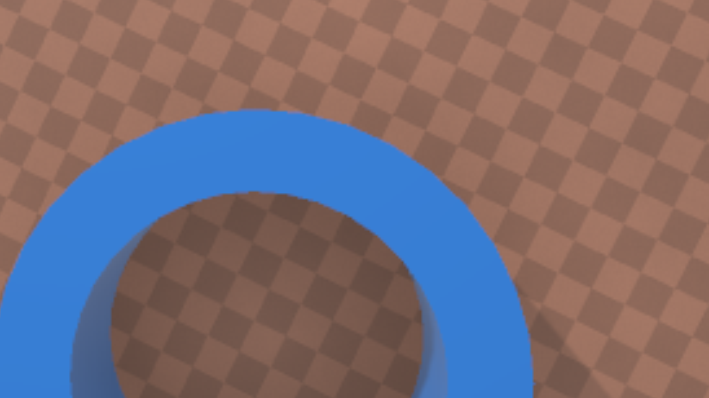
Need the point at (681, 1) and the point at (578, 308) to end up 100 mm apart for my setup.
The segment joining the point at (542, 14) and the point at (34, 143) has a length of 126 mm.
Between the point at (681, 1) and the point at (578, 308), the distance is 76 mm.
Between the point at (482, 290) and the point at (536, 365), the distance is 58 mm.
